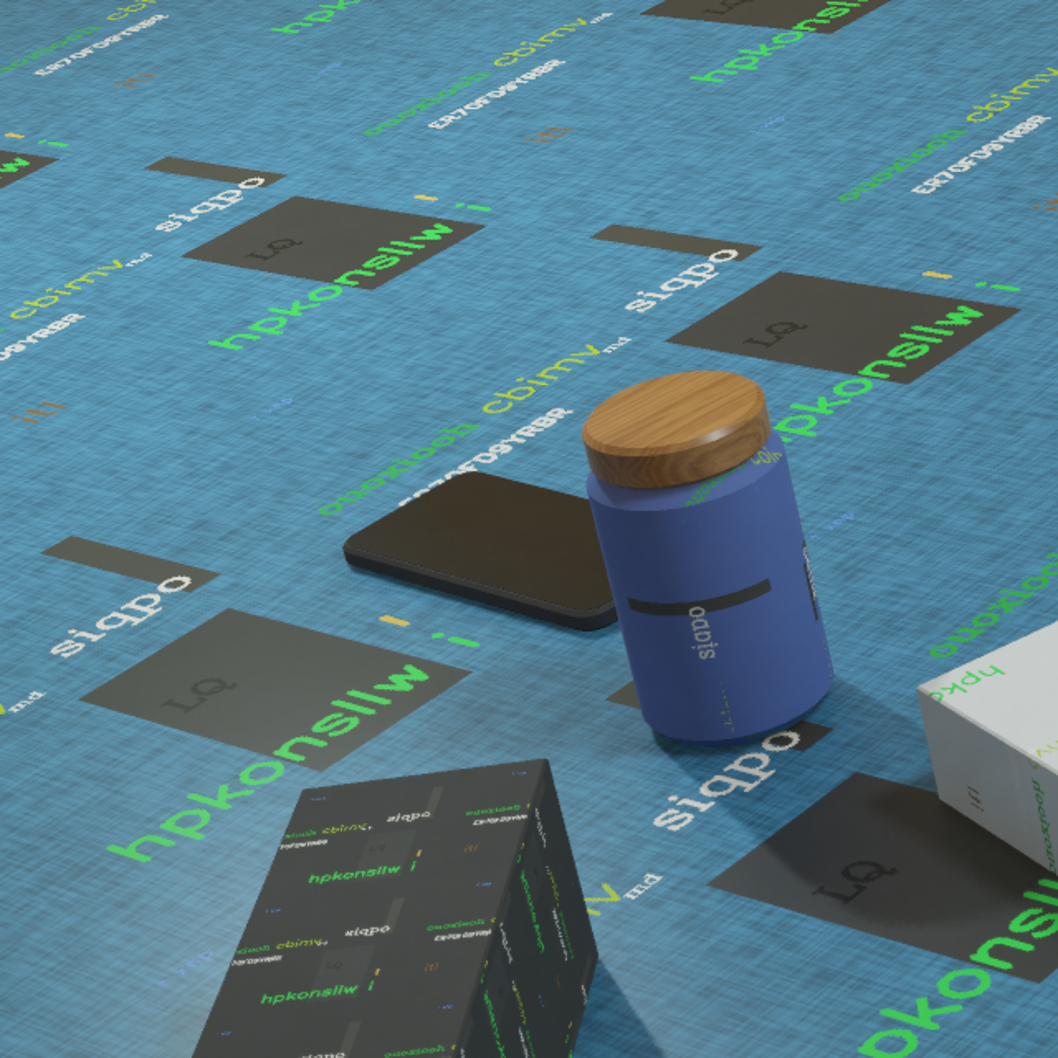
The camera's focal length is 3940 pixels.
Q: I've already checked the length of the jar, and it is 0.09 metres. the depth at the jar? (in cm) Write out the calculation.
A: True span ≈ 9.0 cm (your figure)
Endpoints: (664, 375), (746, 742)
Span in the image = sqrt((746 - 664)^2 + (742 - 375)^2) = 376 px
Distance = focal length * true span / span in the image = 3940 * 9.0 / 376 = 94.3 cm
